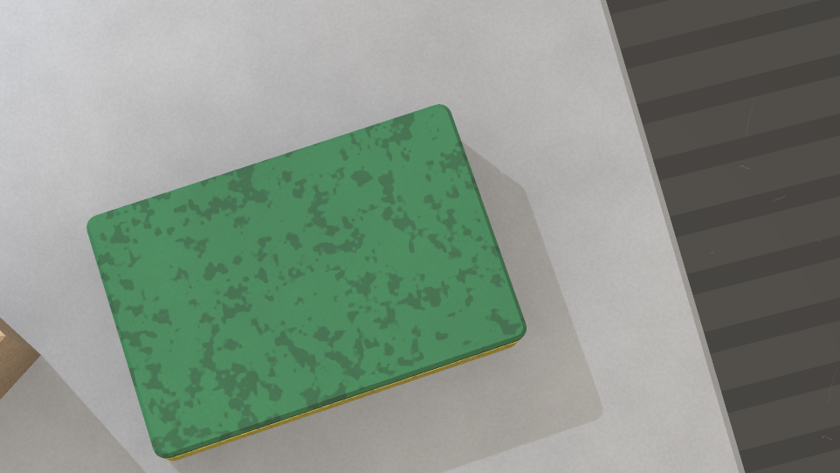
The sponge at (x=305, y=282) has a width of 64 mm.
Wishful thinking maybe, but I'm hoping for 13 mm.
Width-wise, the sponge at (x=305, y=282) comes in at 64 mm.
